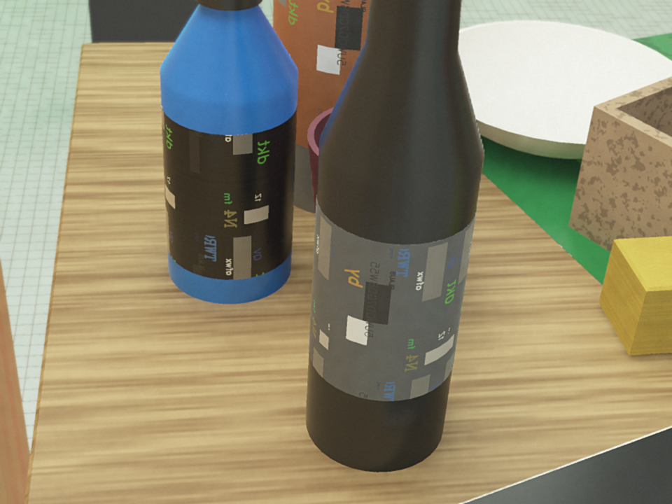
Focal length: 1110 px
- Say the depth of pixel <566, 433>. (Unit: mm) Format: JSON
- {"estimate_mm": 484}
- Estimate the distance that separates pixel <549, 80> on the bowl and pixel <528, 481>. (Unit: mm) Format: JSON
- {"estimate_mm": 373}
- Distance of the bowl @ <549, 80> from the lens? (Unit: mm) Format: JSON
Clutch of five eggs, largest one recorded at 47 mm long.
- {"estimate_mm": 751}
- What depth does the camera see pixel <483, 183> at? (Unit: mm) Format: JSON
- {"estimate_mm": 650}
